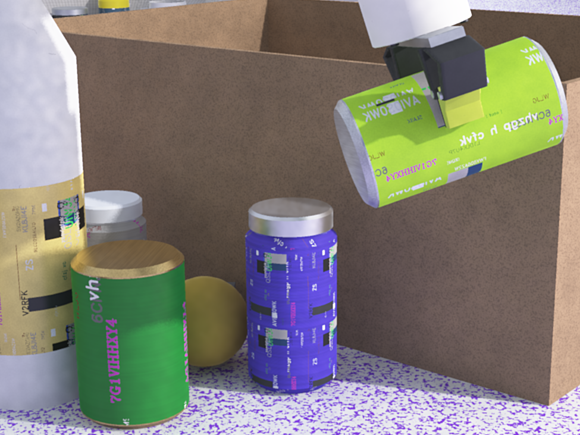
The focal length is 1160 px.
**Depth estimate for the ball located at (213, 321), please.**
about 82.4 cm

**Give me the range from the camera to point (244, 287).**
about 95.2 cm

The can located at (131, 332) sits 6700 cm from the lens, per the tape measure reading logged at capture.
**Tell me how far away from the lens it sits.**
6700 cm can't be right. It looks like about 73.7 cm.

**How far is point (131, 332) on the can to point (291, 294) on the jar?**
about 11.5 cm

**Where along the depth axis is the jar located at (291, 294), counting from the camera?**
about 78.4 cm

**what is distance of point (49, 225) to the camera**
about 76.4 cm

